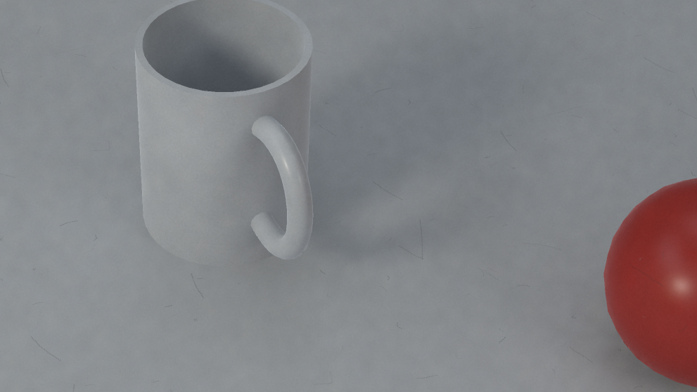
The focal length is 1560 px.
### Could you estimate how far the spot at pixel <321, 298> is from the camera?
~63.3 cm

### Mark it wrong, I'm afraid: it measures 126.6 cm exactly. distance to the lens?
126.6 cm

